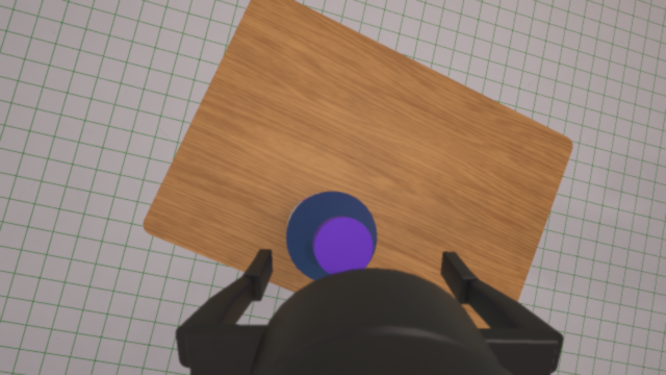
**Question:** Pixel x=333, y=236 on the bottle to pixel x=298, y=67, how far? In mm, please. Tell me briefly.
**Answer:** About 213 millimetres apart.

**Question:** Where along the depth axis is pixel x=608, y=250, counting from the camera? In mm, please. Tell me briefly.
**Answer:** That's 349 millimetres.

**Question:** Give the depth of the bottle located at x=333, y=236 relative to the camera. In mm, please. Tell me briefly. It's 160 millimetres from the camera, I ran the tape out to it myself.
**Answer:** 160 millimetres, as you mentioned.

